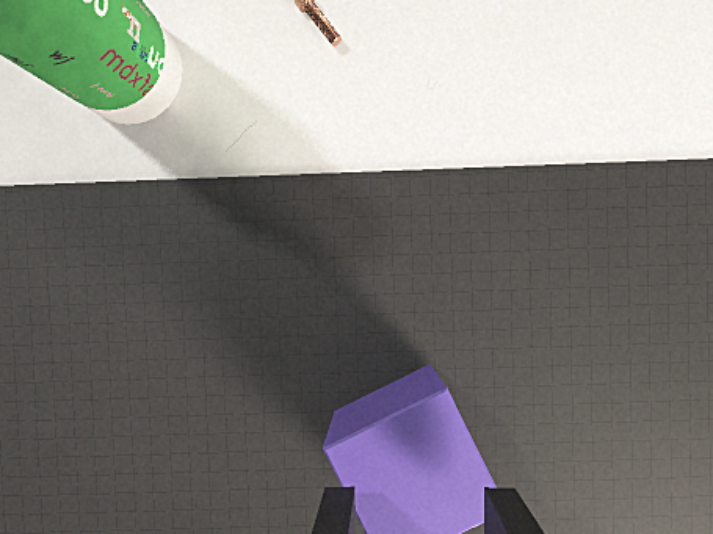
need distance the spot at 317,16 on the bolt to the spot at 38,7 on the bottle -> around 9.7 centimetres
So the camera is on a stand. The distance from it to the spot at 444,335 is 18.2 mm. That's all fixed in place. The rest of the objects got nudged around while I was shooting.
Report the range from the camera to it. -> About 18.2 centimetres, going by the photo. Is 18.2 mm a typo?
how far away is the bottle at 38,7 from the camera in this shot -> around 12.3 centimetres
